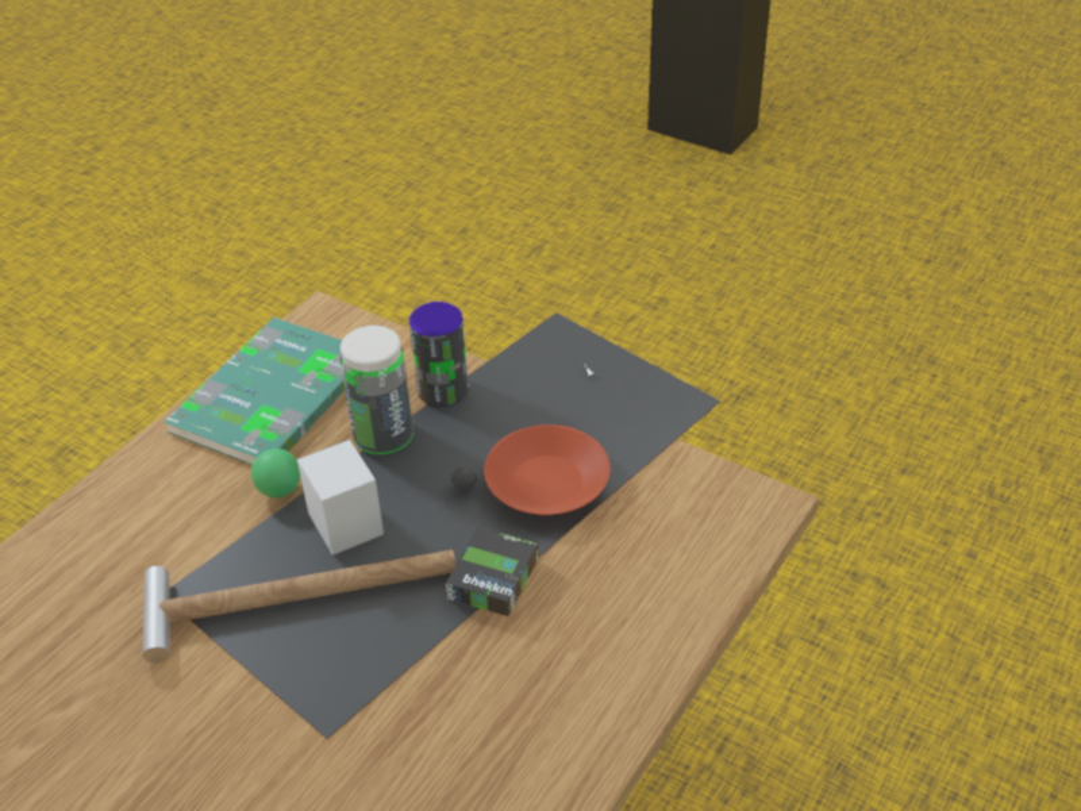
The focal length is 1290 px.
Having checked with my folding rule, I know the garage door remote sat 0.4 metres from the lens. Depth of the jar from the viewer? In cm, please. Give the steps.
Physical size ~ 15.5 cm
Edges: (366, 326), (387, 451)
Size in pixels = sqrt((387 - 366)**2 + (451 - 326)**2) = 127 px
Depth = focal length * physical size / size in pixels = 1290 * 15.5 / 127 = 157.4 cm
